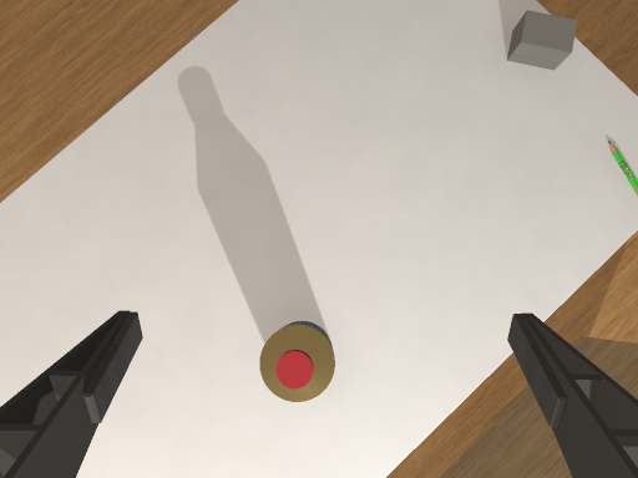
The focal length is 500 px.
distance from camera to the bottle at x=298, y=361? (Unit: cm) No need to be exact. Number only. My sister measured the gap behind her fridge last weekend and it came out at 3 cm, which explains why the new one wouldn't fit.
41

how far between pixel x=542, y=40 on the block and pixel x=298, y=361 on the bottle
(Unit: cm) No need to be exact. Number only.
44

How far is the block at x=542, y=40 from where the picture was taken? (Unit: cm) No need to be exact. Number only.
56

